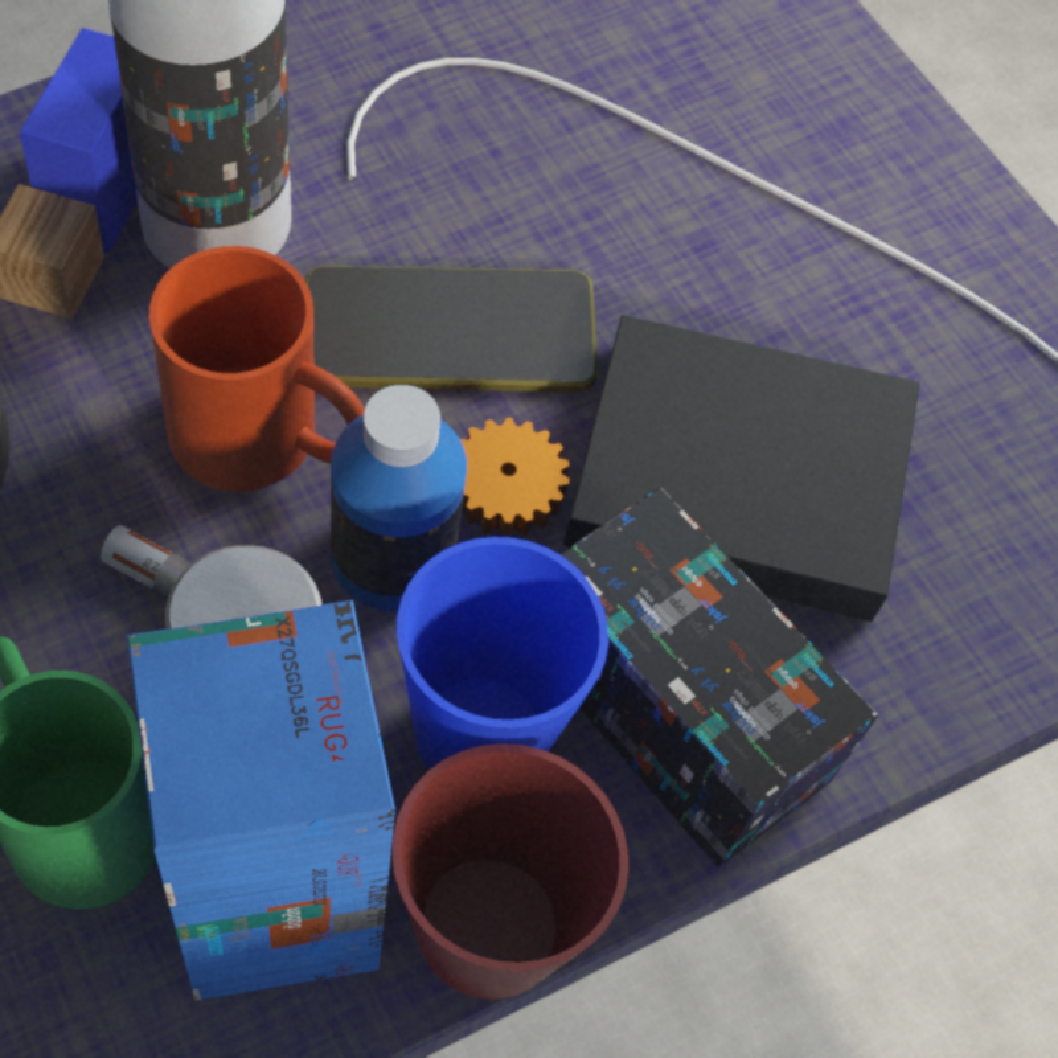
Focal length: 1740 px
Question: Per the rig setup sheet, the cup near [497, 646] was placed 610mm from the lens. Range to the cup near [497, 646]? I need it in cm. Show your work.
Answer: Distance ~ 61.0 cm (from the question)
No estimate is needed, so the answer is 61.0 cm.
